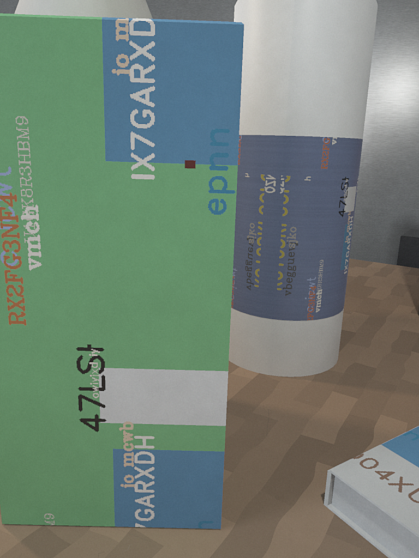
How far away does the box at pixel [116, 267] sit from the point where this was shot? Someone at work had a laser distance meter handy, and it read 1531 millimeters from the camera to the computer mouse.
163 millimeters, roughly.
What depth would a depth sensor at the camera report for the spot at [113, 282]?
Close to 164 millimeters.
